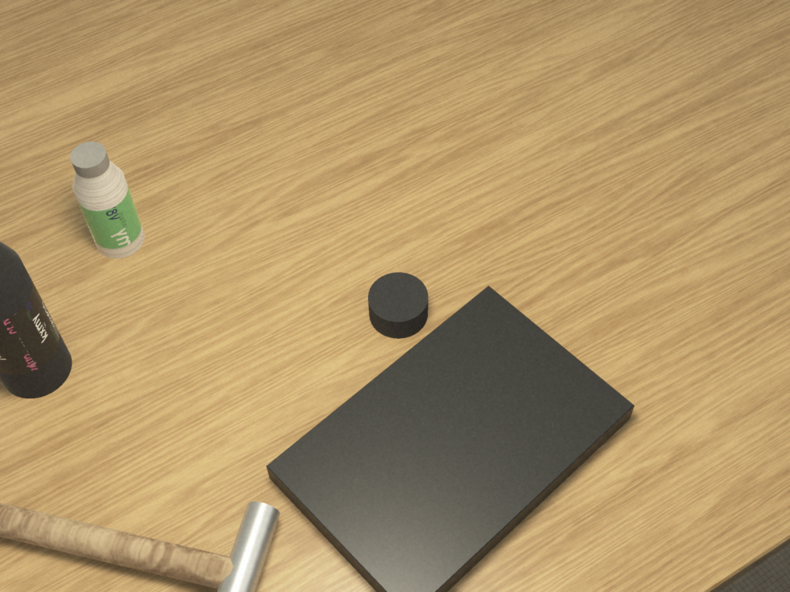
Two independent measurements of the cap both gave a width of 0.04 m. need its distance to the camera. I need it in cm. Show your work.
Real size = 4.0 cm (from the question)
Endpoints: (368, 305), (427, 305)
Size in pixels = 427 − 368 = 59 px
Focal length ≈ 1060 px
Distance from the camera = focal length × real size / size in pixels = 1060 × 4.0 / 59 = 71.9 cm
